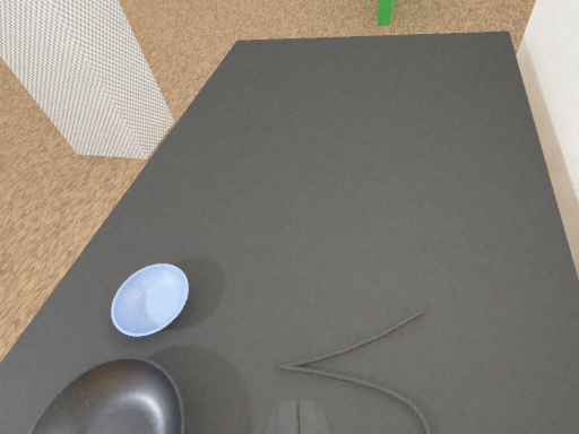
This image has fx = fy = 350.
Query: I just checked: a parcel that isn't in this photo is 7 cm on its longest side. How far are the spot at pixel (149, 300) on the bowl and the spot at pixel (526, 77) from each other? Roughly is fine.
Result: Roughly 82 cm.
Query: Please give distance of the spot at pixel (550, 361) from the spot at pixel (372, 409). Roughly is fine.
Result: Roughly 18 cm.
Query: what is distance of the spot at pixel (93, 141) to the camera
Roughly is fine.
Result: Roughly 199 cm.
